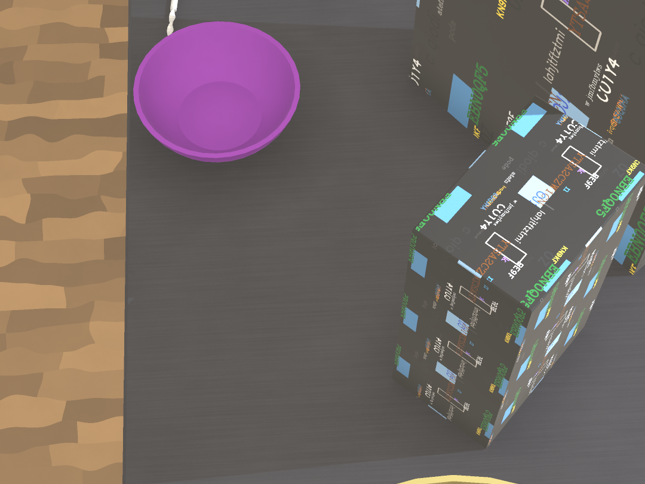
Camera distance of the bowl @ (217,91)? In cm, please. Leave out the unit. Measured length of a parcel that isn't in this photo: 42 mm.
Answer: 79
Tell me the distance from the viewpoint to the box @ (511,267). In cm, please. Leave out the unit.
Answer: 55.2
